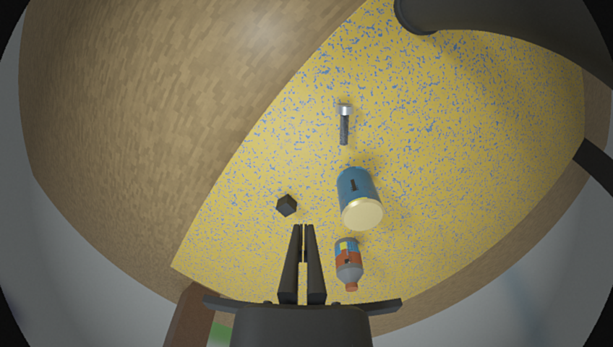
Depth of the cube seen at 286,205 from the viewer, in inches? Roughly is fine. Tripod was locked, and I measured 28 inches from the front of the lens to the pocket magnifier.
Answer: about 16 inches
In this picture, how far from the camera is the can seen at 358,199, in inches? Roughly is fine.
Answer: about 12 inches
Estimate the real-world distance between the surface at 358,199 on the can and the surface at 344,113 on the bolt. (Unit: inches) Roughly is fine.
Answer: about 5 inches
